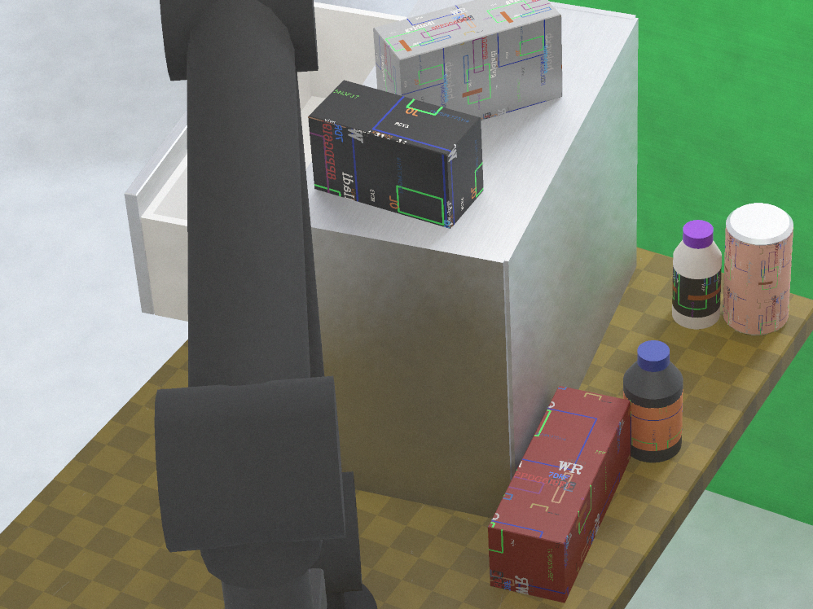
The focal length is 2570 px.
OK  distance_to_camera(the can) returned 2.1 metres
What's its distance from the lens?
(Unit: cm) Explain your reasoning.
Distance = 210.0 cm, as given
No estimate is needed, so the answer is 210.0 cm.
